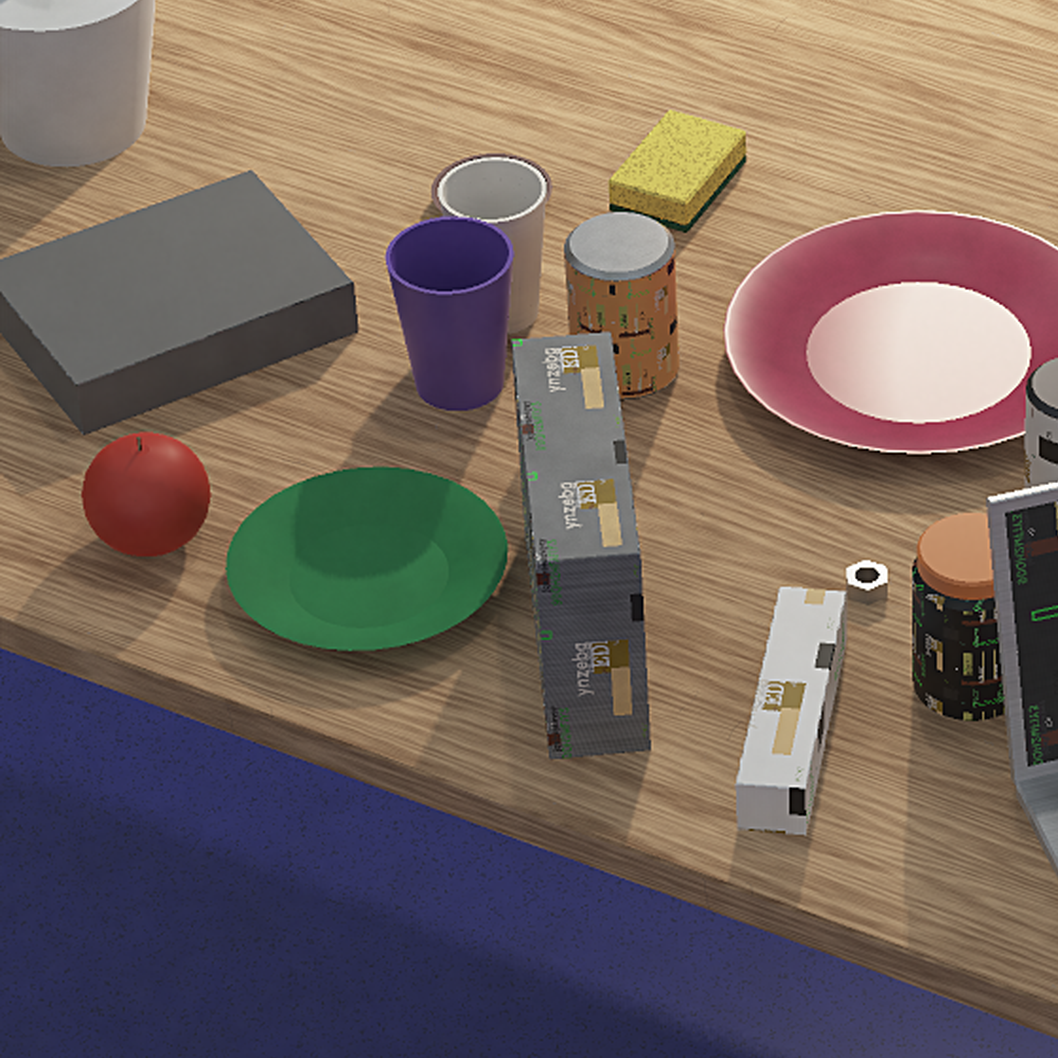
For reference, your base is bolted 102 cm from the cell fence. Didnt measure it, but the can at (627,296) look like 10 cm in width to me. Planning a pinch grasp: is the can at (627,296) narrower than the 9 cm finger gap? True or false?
true
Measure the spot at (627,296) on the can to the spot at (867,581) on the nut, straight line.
The 3D distance between the spot at (627,296) on the can and the spot at (867,581) on the nut comes to 26 cm.
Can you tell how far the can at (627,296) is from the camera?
The depth of the can at (627,296) is 337 cm.
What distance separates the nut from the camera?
The scene depth at the nut is 330 cm.
